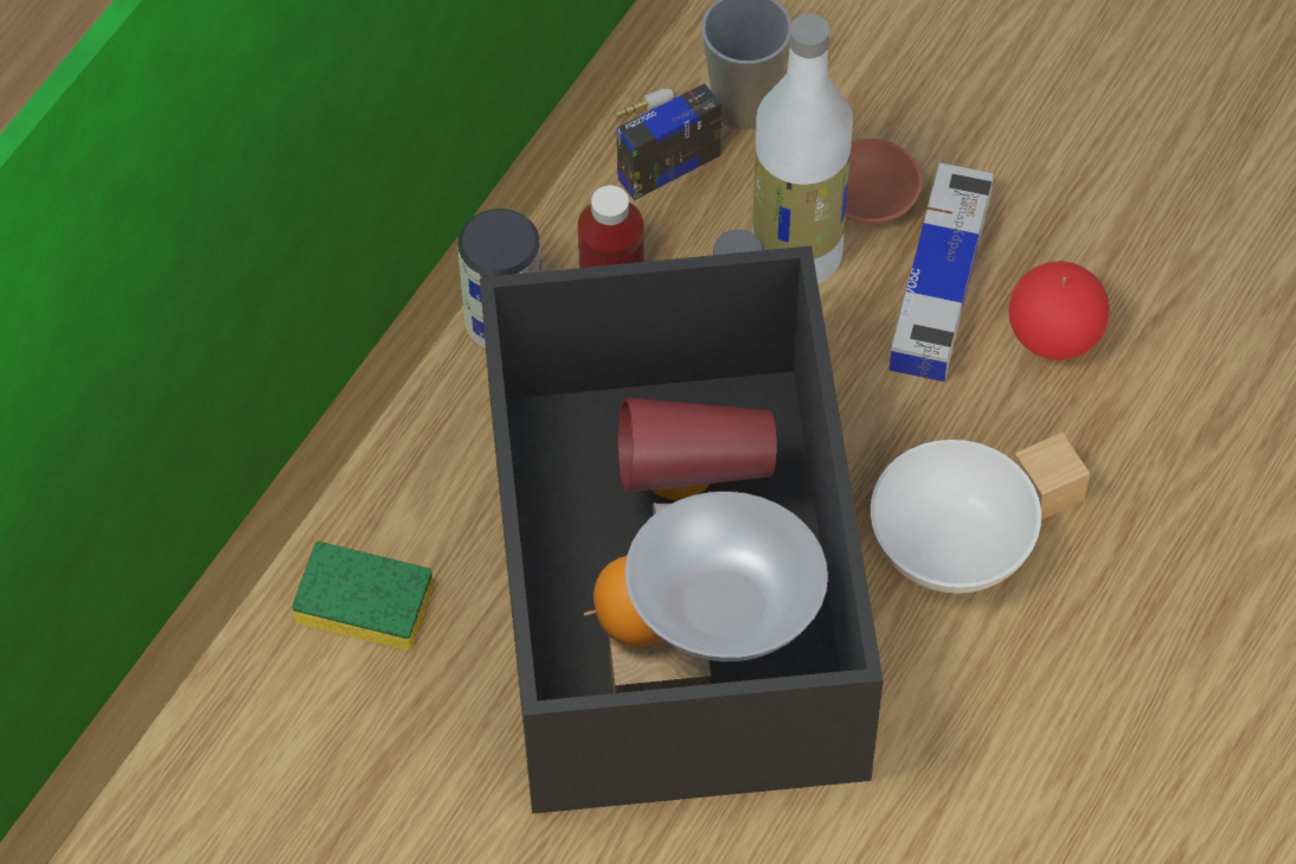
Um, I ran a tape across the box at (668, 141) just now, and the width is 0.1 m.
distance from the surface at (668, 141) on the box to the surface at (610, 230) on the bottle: 0.13 m
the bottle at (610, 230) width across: 0.05 m
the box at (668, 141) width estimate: 0.1 m
